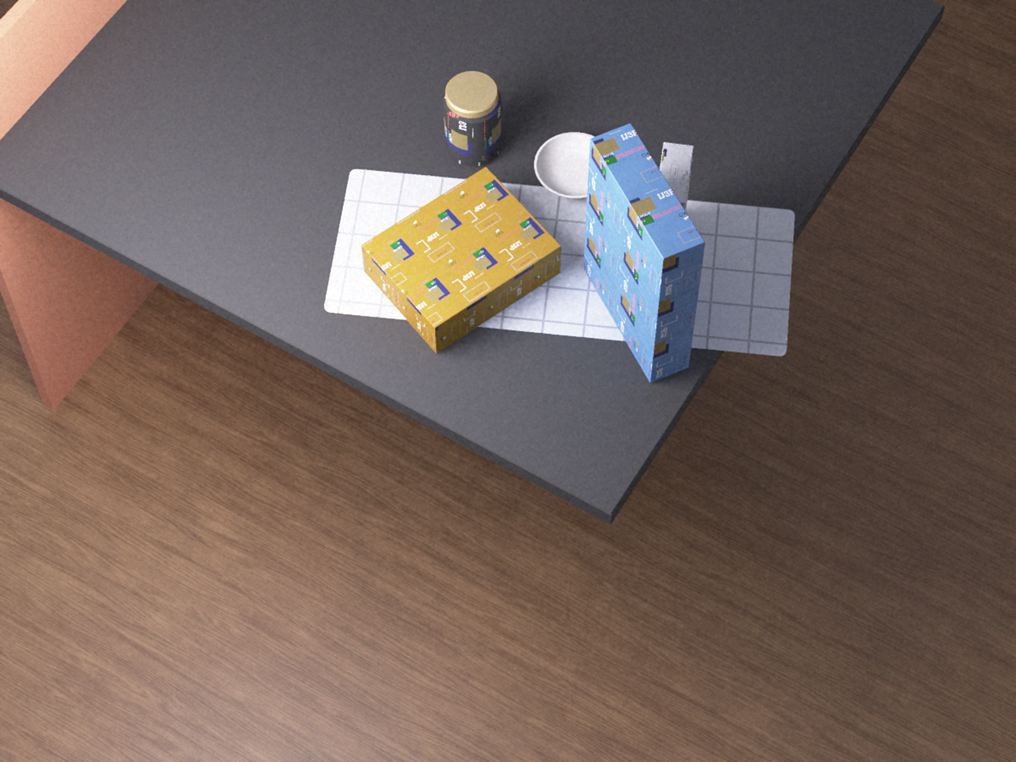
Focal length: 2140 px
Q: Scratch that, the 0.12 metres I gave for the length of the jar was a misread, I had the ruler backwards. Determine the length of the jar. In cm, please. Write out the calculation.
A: Distance from the camera ≈ 291.5 cm
Edges: (472, 71), (472, 165)
Size in pixels = 165 - 71 = 94 px
Actual size = distance from the camera · size in pixels / focal length = 291.5 · 94 / 2140 = 12.8 cm
